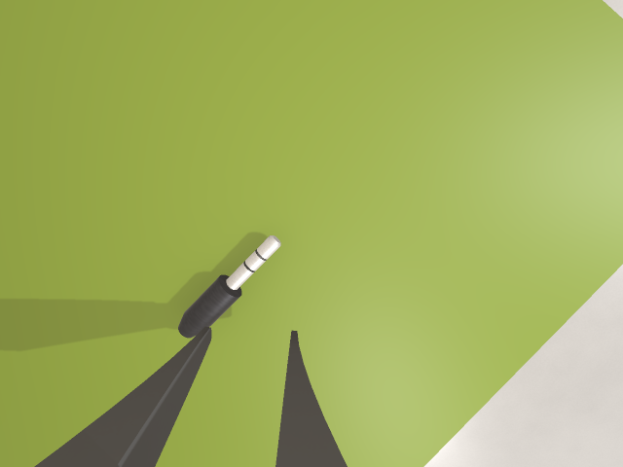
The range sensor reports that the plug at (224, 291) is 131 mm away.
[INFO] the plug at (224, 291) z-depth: 131 mm
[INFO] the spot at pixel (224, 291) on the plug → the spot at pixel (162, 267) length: 34 mm
